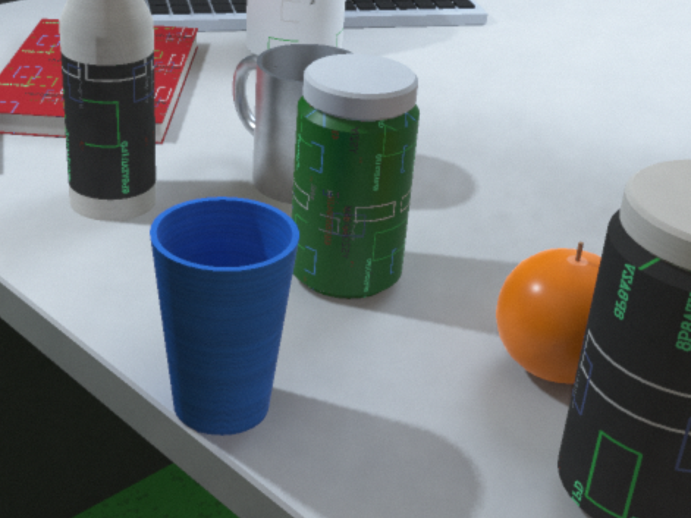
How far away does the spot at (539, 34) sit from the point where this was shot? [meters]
1.051 meters
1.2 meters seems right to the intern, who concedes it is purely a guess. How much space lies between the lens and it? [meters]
1.051 meters
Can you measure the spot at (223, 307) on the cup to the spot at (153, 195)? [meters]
0.246 meters
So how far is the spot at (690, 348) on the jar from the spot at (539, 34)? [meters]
0.663 meters
